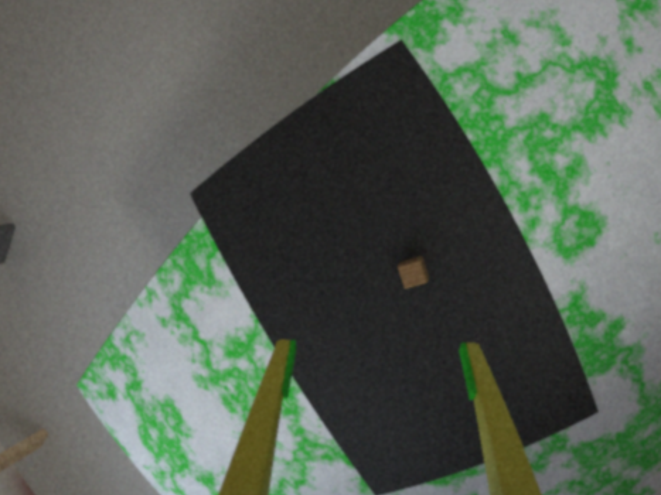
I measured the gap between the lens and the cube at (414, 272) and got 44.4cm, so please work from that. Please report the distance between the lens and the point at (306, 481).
58.6cm.

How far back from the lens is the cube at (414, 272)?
44.4cm.

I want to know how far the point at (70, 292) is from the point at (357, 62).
247.7cm.

